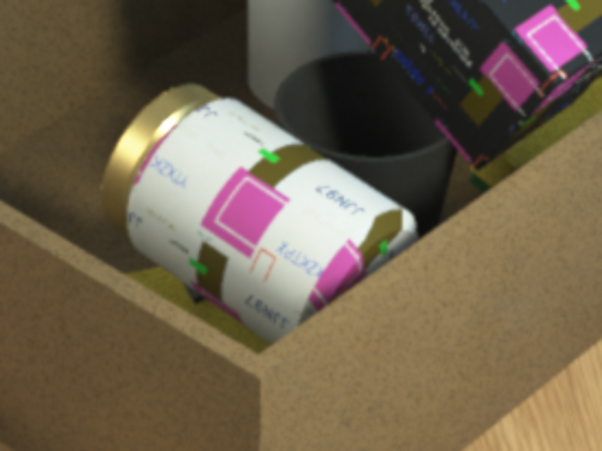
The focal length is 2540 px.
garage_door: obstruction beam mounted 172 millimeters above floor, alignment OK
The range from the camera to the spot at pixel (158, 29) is 1266 millimeters.
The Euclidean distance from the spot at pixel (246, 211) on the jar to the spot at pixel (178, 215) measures 31 millimeters.
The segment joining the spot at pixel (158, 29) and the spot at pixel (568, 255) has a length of 300 millimeters.
